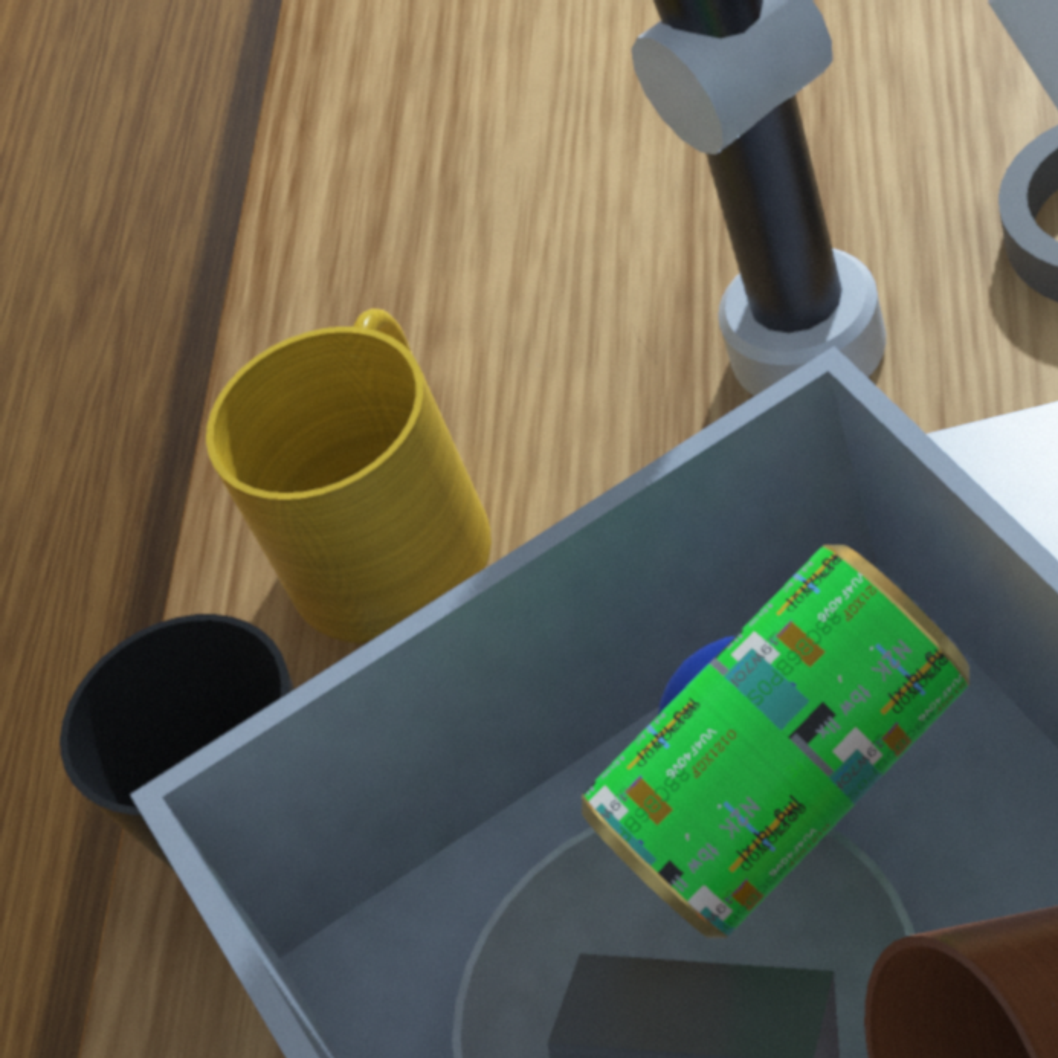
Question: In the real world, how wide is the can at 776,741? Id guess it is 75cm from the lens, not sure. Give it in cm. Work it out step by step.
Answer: Distance from the camera ≈ 76.5 cm
Edge pixels: (704, 670), (849, 810)
Apparent span = sqrt((849 - 704)^2 + (810 - 670)^2) = 202 px
Focal length ≈ 2390 px
Real span = distance from the camera * apparent span / focal length = 76.5 * 202 / 2390 = 6.5 cm
